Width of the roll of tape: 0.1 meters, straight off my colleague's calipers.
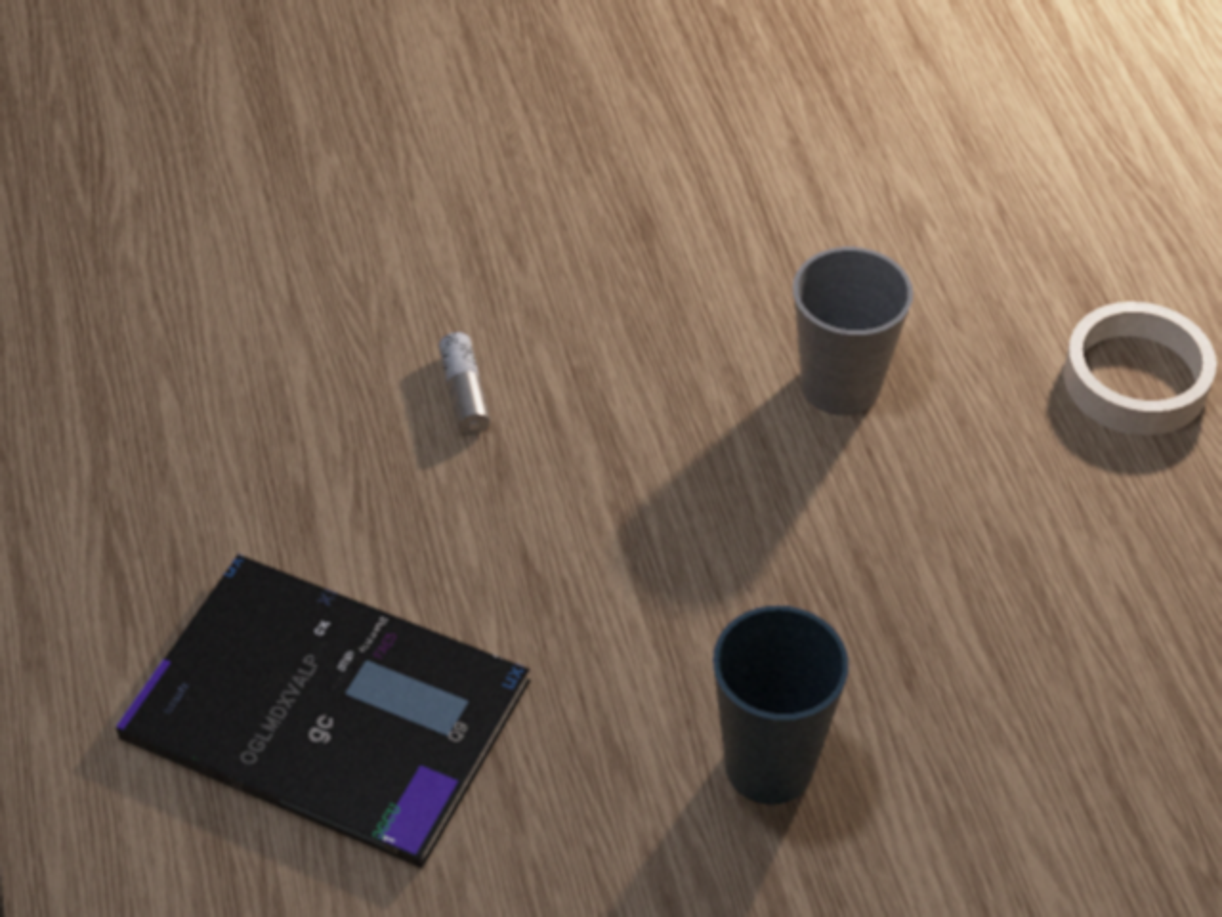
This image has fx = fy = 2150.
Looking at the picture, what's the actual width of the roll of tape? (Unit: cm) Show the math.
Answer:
True size = 10.0 cm (given)
Answer: 10.0 cm
